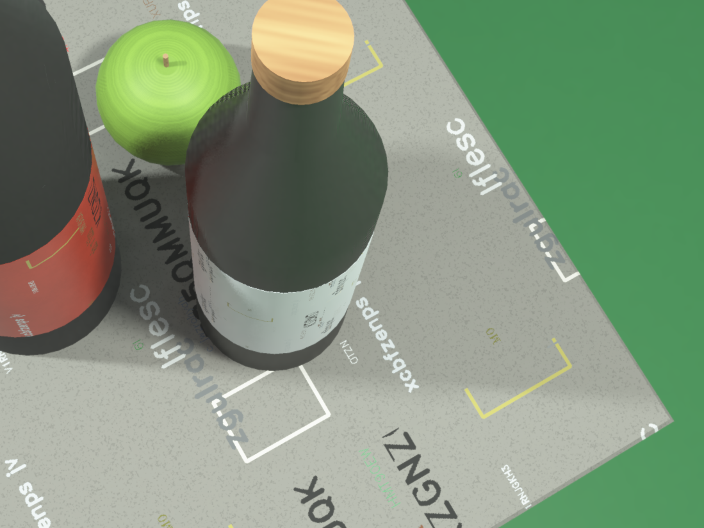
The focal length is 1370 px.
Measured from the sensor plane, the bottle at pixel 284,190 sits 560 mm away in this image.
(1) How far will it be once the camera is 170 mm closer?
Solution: 390 mm
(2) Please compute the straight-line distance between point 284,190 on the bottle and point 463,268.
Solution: 296 mm
